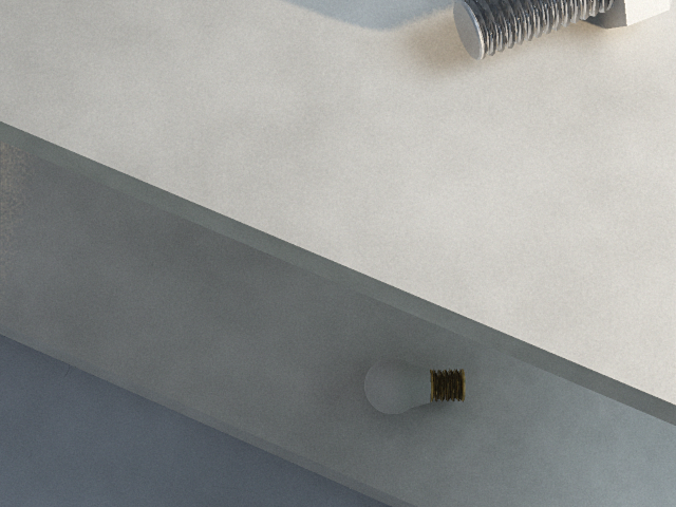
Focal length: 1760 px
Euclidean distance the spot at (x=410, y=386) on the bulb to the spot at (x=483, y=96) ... 19 centimetres
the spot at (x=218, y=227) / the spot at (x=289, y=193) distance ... 2.5 centimetres
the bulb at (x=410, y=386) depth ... 70.2 centimetres
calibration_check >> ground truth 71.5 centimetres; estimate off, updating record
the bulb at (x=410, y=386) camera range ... 71.5 centimetres
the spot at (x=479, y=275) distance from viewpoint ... 52.7 centimetres
